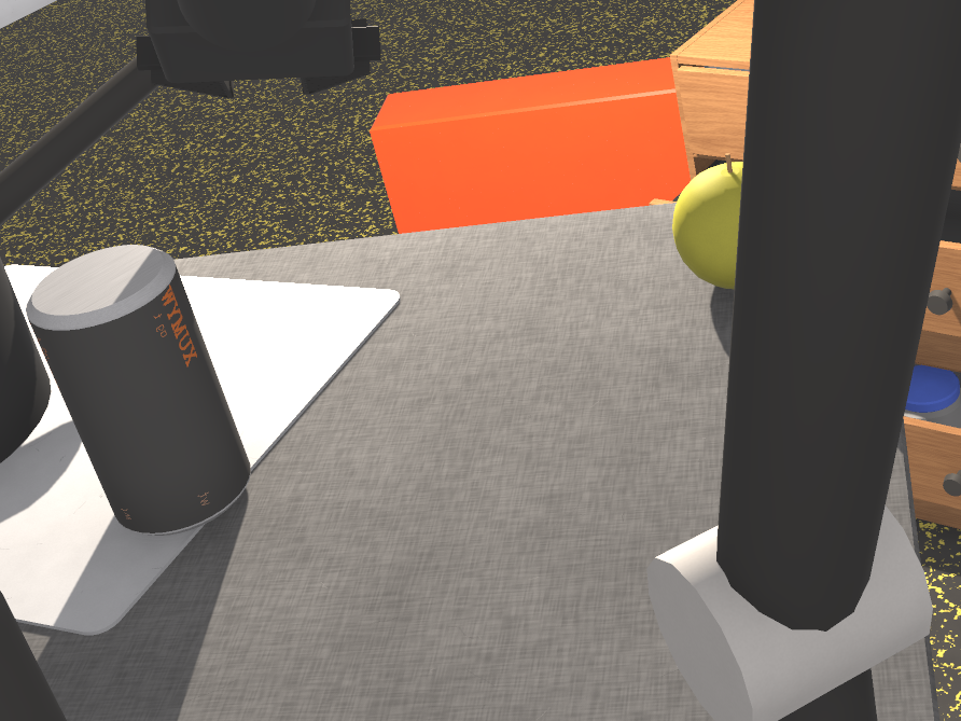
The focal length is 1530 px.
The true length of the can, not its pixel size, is 134mm.
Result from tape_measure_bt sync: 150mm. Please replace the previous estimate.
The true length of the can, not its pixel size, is 150mm.
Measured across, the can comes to 71mm.
